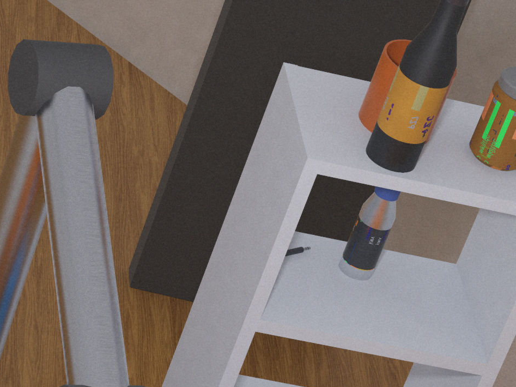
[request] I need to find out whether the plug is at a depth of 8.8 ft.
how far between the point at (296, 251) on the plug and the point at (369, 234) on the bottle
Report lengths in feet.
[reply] 0.3 ft.
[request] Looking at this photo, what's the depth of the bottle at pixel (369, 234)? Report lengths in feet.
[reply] 11.5 ft.
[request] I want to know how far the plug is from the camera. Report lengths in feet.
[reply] 11.6 ft.
